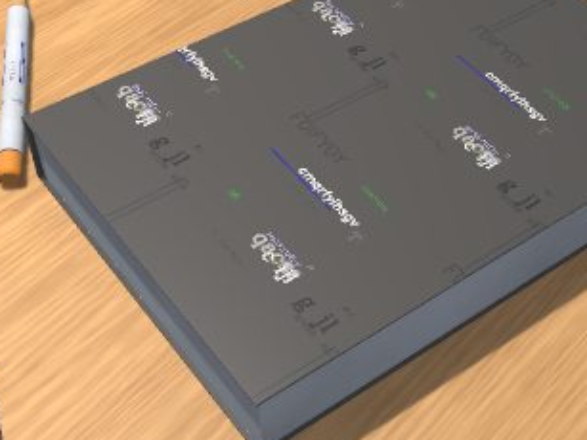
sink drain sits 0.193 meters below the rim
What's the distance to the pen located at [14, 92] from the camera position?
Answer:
The camera is 0.453 meters from the pen located at [14, 92].
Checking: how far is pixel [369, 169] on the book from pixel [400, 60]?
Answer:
Approximately 0.059 meters.
